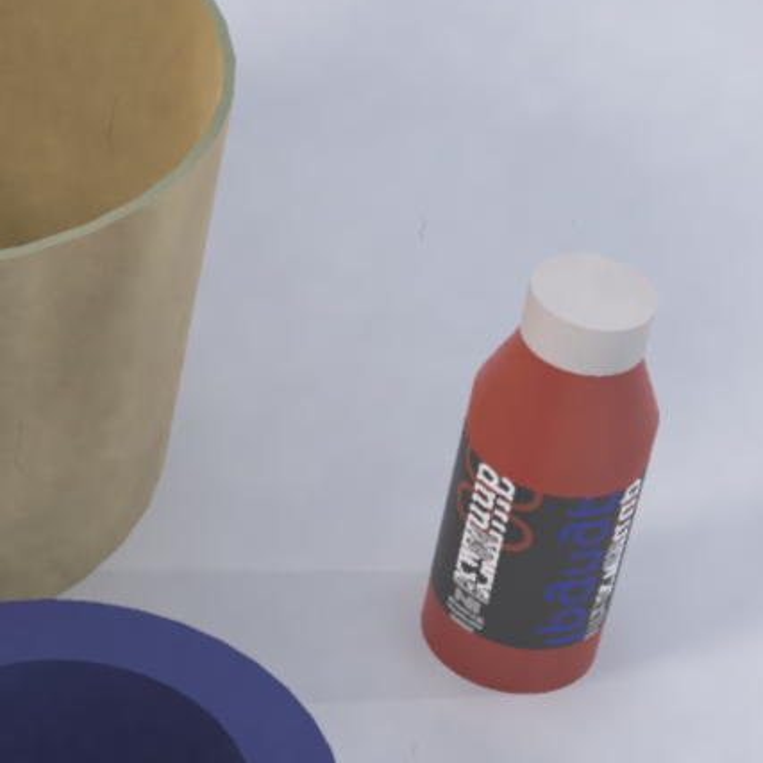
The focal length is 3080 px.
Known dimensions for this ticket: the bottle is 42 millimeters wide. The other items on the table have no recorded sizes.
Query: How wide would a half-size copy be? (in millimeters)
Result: 21
